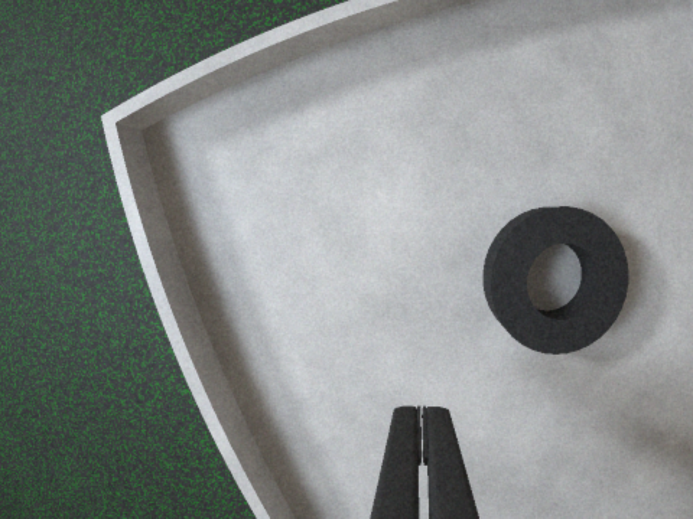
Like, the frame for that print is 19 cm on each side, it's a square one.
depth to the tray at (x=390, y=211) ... 19.3 cm
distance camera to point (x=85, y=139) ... 21.1 cm
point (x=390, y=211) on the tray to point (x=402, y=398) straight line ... 8.6 cm
